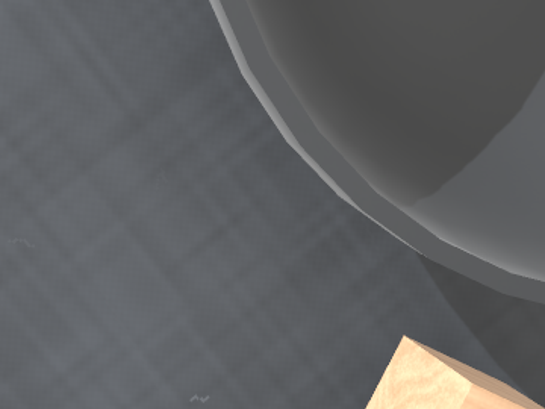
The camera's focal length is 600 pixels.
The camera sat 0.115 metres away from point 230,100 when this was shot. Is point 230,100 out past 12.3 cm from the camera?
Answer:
no
